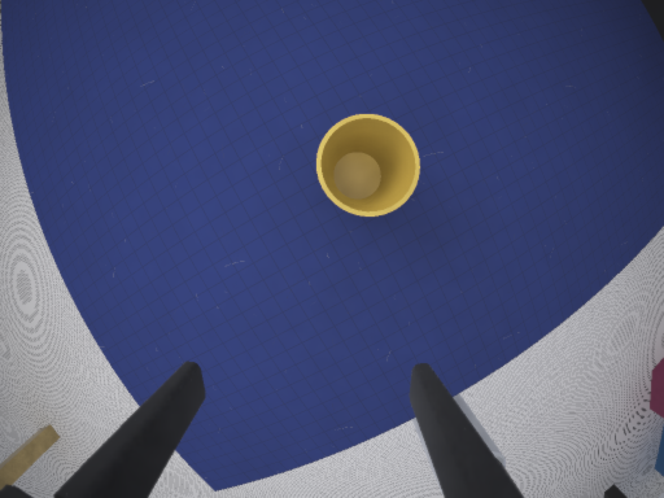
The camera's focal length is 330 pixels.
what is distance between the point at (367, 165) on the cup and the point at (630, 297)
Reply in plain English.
Around 172.6 cm.

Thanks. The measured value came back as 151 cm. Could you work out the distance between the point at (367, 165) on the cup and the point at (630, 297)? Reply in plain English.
It's 151 cm, as stated.

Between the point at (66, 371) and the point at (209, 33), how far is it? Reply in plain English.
I get 142.2 cm.

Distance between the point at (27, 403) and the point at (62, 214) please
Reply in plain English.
169 cm

